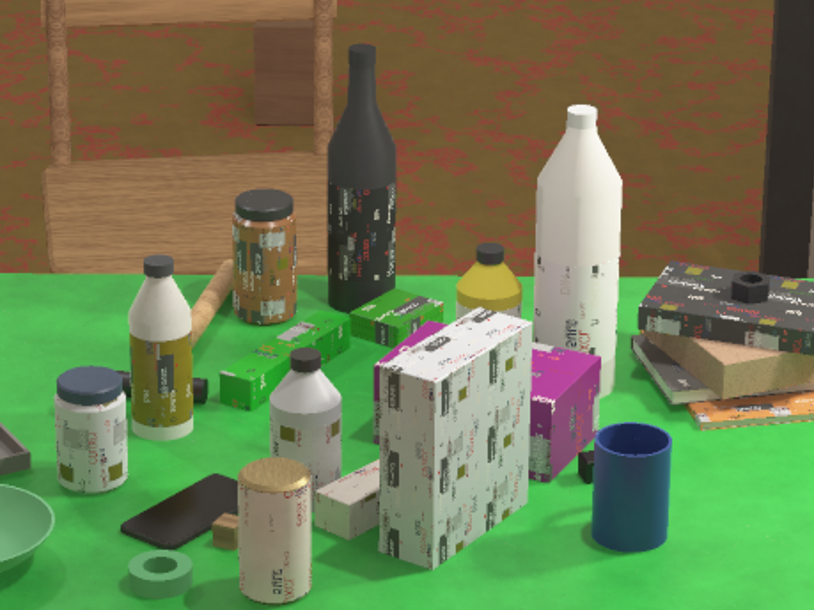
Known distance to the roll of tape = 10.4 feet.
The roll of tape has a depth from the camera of 10.4 feet.
